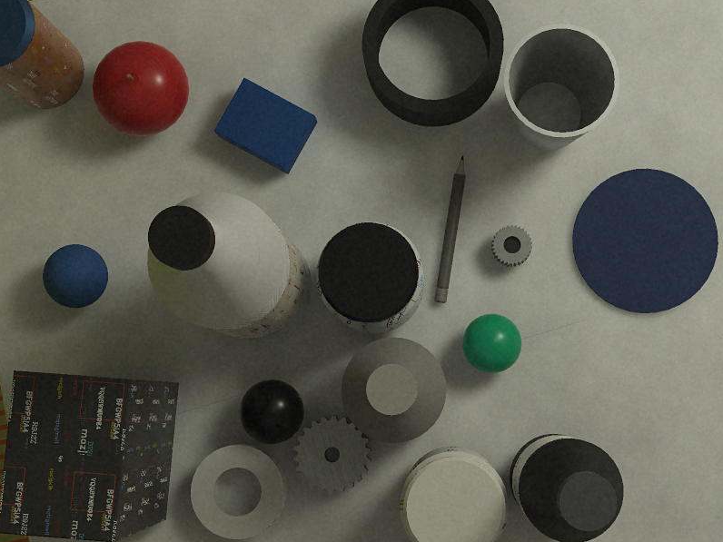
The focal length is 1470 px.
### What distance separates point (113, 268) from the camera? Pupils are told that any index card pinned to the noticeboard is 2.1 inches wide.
40.1 inches

